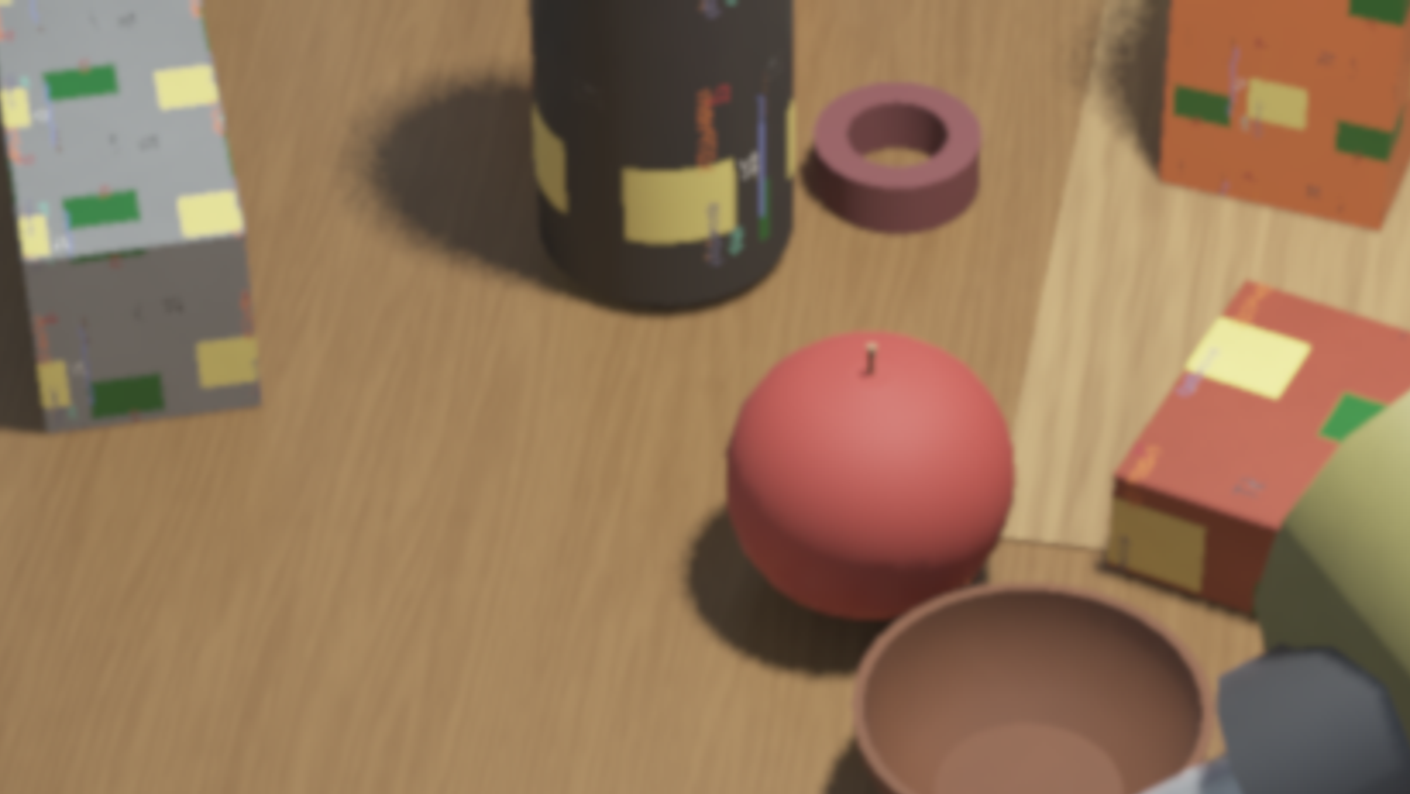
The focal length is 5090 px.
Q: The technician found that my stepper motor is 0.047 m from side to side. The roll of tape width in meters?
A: 0.05
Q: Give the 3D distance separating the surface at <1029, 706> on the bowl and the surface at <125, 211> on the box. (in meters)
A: 0.31
